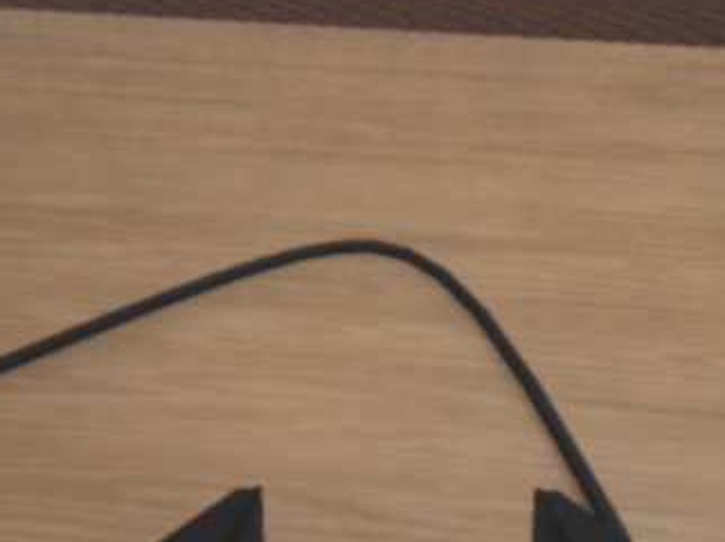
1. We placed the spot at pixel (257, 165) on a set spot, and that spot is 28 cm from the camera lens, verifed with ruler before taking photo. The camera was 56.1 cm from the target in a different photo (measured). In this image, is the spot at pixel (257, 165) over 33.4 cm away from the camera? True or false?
false
